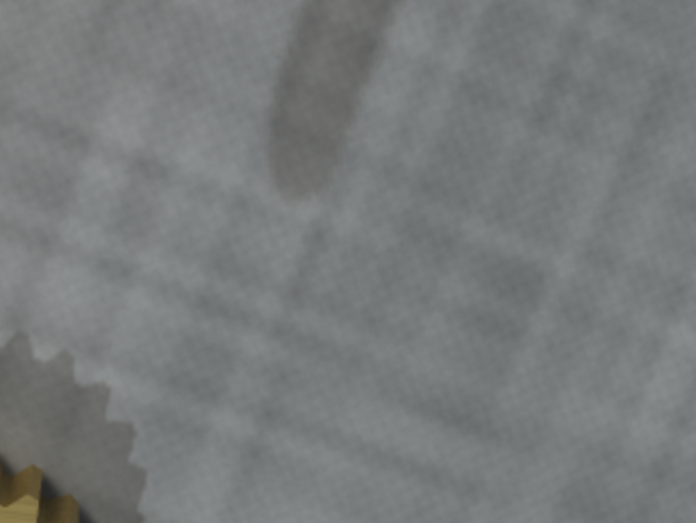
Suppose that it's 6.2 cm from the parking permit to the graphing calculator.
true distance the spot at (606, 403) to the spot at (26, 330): 8.2 cm
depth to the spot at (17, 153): 16.2 cm
